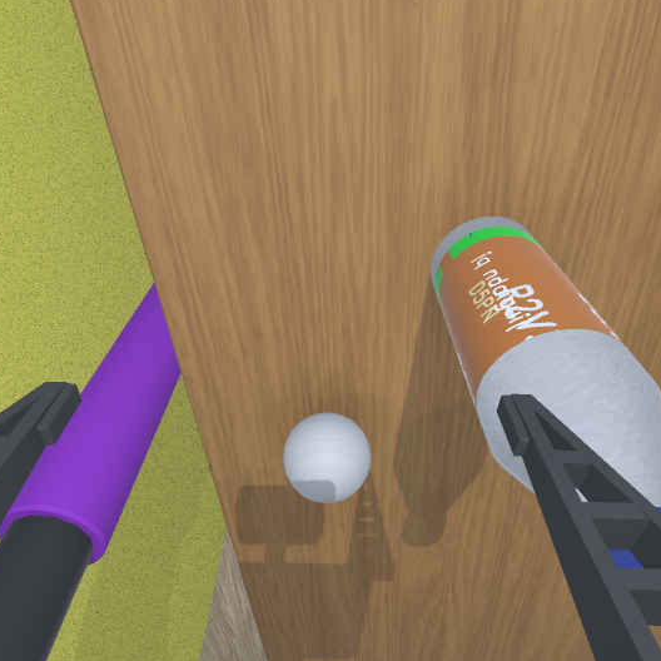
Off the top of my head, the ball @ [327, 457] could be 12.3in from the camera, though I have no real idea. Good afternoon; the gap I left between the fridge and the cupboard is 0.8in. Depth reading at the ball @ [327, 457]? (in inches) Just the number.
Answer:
12.2
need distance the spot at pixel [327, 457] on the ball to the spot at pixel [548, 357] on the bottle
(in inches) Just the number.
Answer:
6.9
